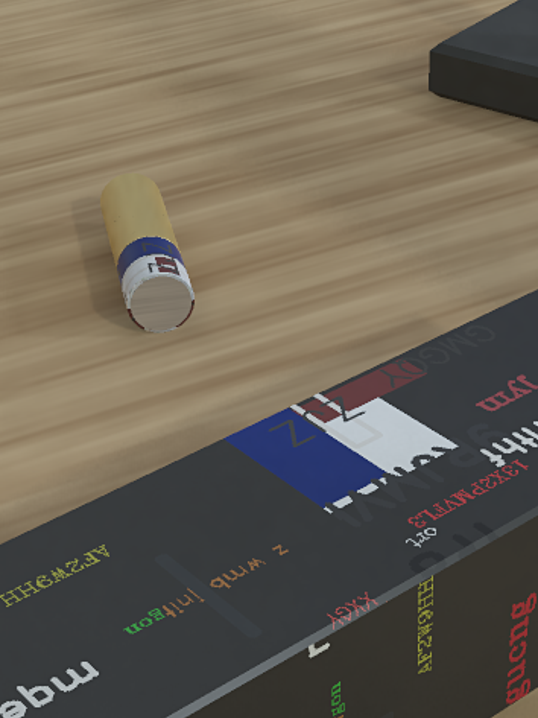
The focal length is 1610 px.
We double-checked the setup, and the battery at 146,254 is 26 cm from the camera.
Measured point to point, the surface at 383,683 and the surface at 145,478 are 3.5 cm apart.
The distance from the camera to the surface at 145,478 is 17.9 cm.
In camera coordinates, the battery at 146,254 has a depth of 26 cm.
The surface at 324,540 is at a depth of 16.8 cm.
